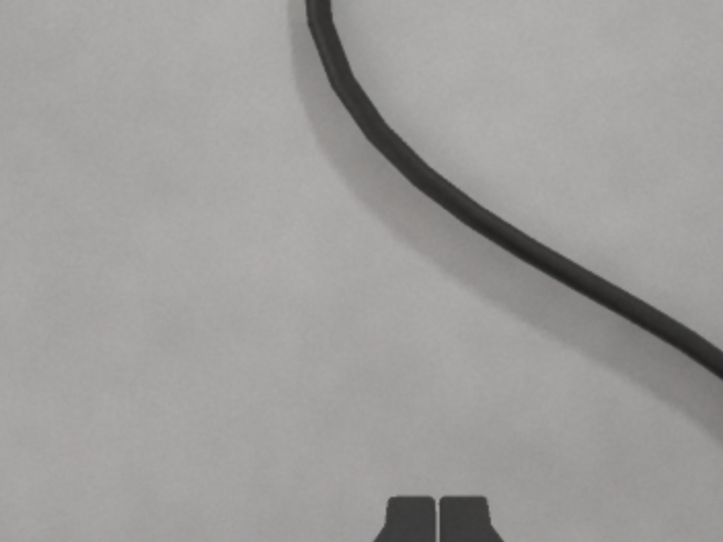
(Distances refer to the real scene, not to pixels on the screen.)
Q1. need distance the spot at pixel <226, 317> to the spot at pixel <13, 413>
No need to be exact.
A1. 0.05 m

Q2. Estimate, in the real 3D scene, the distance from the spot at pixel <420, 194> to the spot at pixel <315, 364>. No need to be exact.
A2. 0.04 m

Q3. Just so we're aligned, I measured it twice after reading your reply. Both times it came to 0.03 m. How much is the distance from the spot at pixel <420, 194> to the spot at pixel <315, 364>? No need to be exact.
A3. 0.03 m

